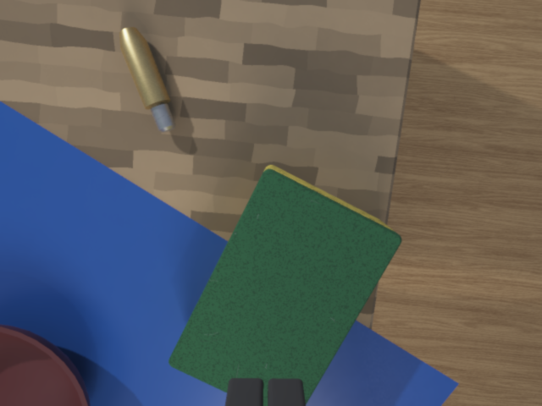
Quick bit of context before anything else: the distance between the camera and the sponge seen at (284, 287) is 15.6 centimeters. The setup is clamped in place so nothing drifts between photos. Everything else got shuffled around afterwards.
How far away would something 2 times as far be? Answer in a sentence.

It works out to 31.2 centimeters.

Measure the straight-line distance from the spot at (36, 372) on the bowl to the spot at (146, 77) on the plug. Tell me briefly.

16.7 centimeters

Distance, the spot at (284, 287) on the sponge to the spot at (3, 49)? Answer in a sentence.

It comes to 17.3 centimeters.

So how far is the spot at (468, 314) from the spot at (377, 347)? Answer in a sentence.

It comes to 95.3 centimeters.

